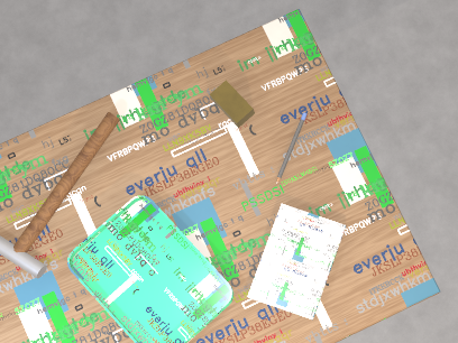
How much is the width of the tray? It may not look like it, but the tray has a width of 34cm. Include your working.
Real span = 34.0 cm, as given
So the width is 34.0 cm.
